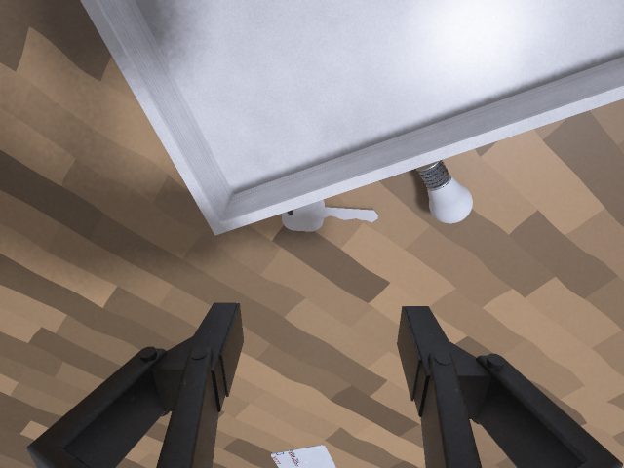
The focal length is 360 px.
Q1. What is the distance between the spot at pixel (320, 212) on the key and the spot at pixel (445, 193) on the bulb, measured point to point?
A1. About 2.8 inches apart.

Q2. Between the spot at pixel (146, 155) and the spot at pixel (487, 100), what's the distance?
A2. Roughly 7.3 inches.

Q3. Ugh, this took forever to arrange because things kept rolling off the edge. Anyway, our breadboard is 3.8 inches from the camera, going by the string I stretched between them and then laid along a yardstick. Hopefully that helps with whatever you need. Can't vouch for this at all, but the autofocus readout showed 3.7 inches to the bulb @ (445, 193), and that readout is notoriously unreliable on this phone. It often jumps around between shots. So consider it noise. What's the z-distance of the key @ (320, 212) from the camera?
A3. That's 8.5 inches.

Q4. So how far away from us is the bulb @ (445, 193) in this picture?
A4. Approximately 7.6 inches.

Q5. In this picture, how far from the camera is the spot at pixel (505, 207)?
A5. Approximately 8.6 inches.

